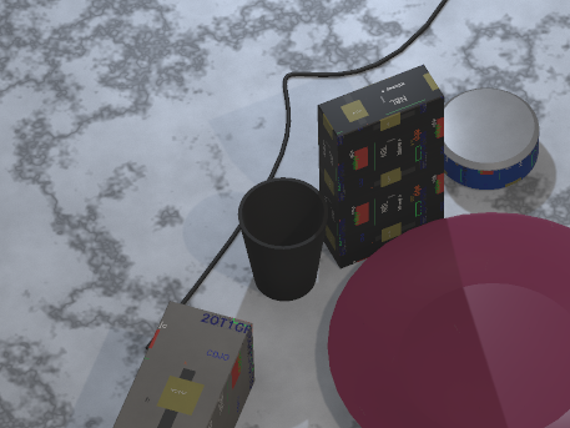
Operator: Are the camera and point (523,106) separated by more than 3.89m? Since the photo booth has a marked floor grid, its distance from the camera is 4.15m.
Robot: yes
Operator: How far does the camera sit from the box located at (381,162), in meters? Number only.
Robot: 4.01
